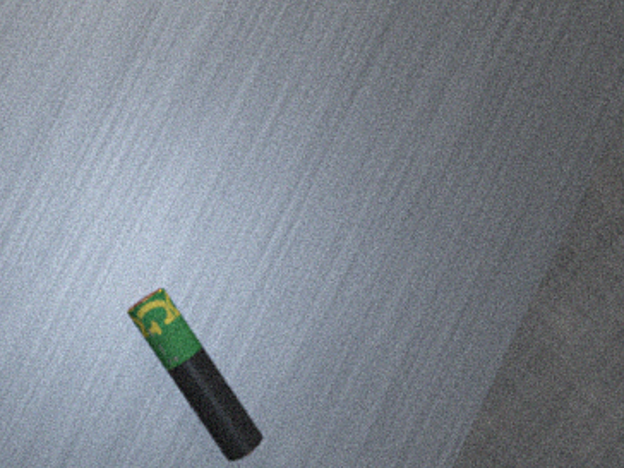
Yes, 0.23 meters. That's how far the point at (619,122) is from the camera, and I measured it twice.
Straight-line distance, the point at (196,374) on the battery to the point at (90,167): 0.06 meters.
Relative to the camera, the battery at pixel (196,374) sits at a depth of 0.19 meters.
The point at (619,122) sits 0.23 meters from the camera.
